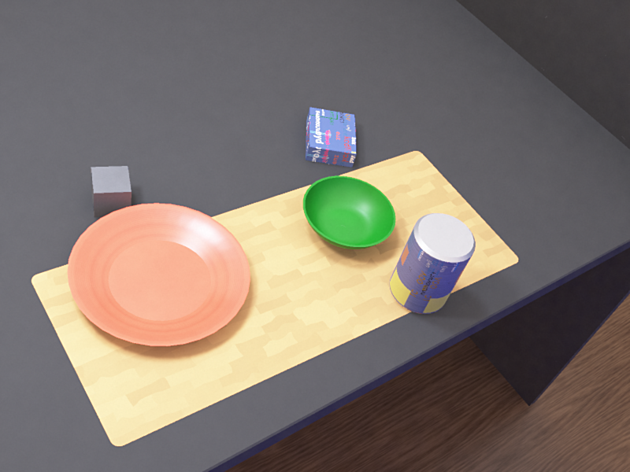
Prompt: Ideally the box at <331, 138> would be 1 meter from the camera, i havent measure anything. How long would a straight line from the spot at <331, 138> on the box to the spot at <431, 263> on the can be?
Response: Looks like 0.29 meters.

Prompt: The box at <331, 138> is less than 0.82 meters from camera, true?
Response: no

